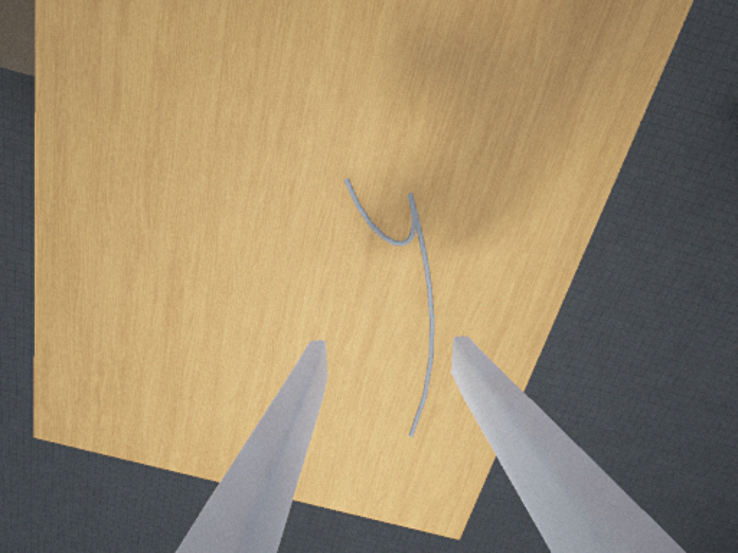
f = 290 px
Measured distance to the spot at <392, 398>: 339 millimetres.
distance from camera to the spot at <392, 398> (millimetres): 339
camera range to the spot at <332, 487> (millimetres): 370
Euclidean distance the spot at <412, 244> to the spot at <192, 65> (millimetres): 269
